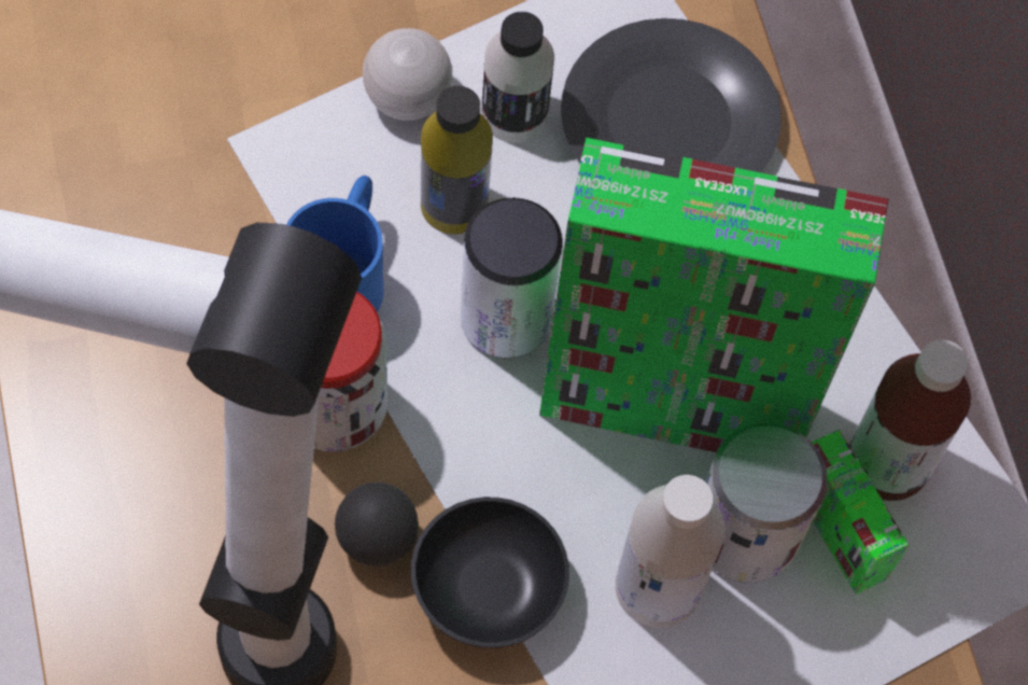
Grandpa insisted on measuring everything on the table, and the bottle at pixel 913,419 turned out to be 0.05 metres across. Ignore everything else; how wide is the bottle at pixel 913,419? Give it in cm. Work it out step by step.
Physical span ≈ 5.0 cm, as given
There's nothing to calculate: the width is 5.0 cm.
